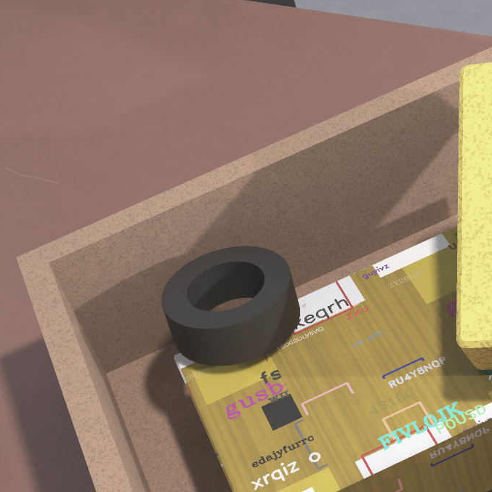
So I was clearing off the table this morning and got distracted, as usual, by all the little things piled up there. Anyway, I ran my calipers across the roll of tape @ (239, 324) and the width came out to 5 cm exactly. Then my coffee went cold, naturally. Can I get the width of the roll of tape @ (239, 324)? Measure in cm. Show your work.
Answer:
True size = 5.0 cm (given)
No estimate is needed, so the answer is 5.0 cm.
